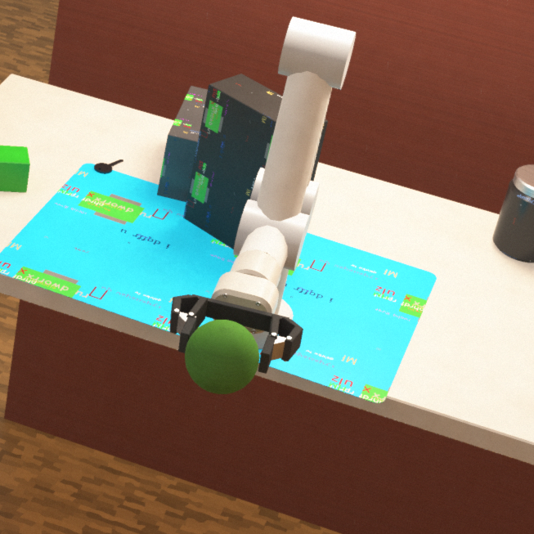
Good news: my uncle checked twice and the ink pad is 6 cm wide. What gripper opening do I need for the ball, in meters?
0.07m
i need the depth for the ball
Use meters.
1.49m
